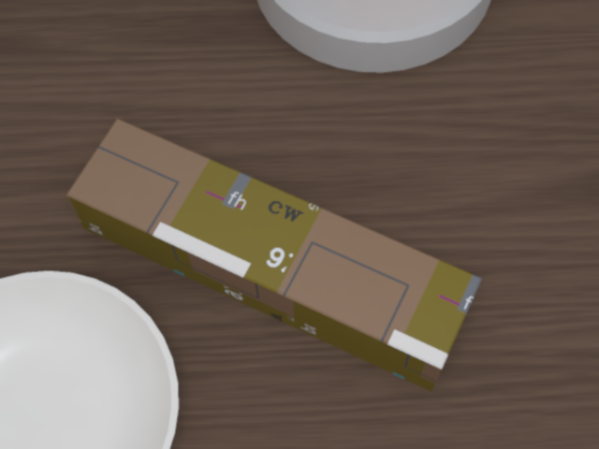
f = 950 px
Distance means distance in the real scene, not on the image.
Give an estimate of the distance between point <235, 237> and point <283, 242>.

0.9 in.

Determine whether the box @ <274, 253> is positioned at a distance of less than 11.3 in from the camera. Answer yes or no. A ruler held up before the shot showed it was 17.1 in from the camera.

No.

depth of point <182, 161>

17.9 in.

